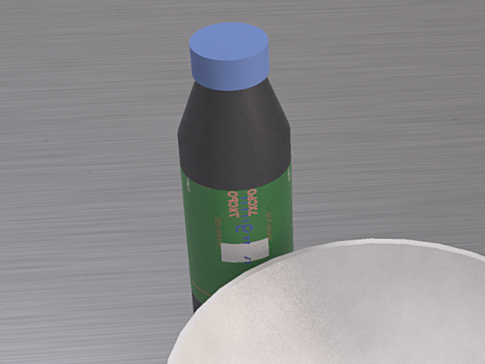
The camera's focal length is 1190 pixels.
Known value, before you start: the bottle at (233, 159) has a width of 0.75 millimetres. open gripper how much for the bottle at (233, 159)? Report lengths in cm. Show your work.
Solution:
0.75 millimetres can't be right, so I'll go by the picture.
Depth ≈ 47.4 cm
Endpoints: (181, 170), (291, 161)
Size in the image = √((291 − 181)² + (170 − 161)²) = 110 px
Real size = depth × size in the image / focal length = 47.4 × 110 / 1190 = 4.4 cm
